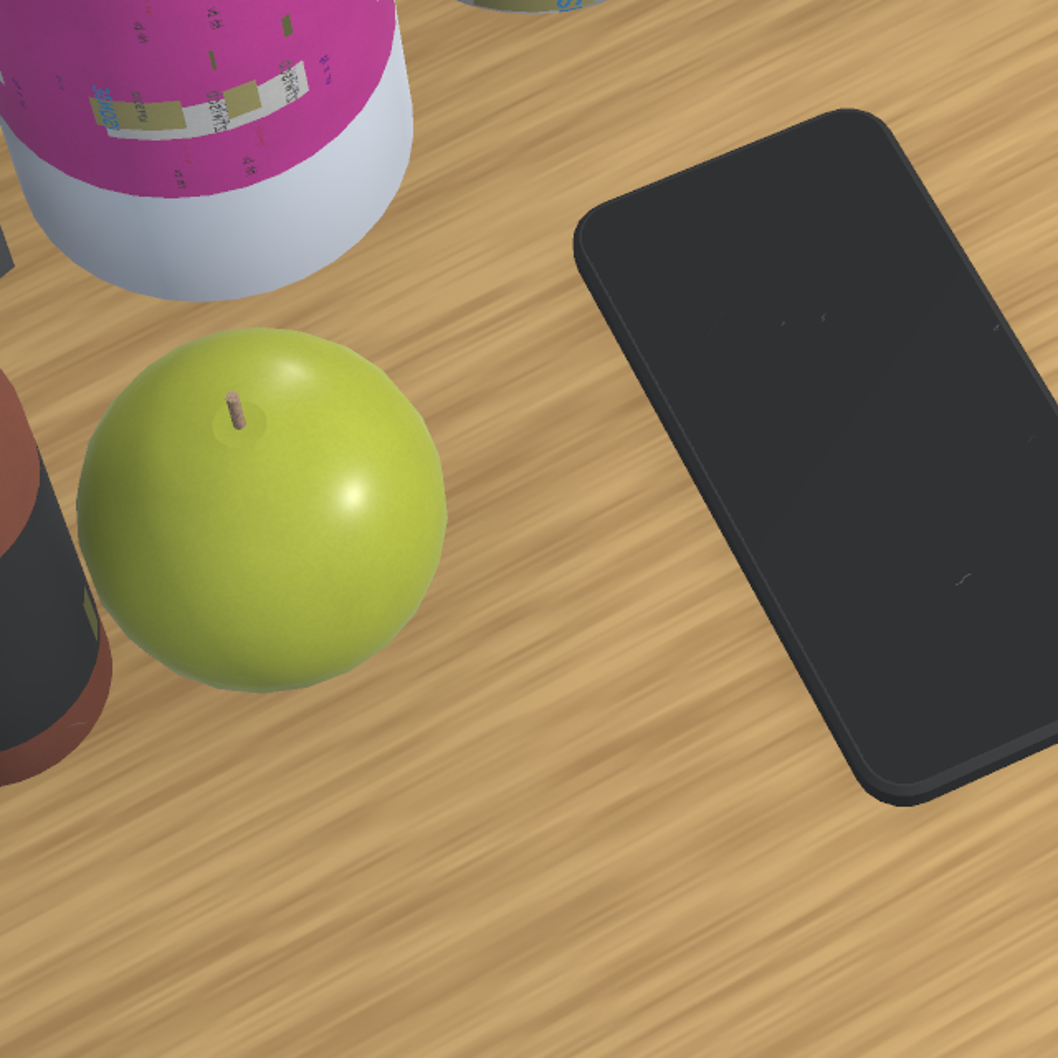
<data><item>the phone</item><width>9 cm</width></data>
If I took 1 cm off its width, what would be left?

That would be 8 cm.

